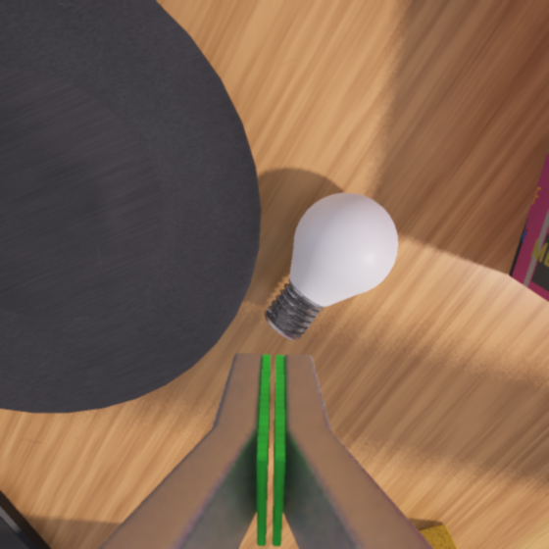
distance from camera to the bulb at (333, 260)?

0.128 m

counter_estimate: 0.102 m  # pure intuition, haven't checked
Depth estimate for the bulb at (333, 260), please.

0.128 m

